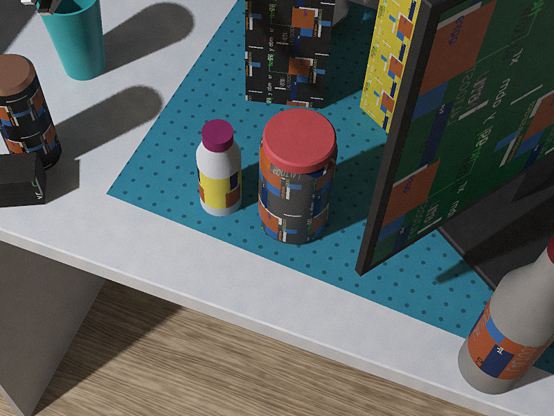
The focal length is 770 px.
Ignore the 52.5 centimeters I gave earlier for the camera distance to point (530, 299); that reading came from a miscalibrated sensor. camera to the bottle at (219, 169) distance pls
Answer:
Around 74.2 centimeters
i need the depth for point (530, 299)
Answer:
Around 58.5 centimeters
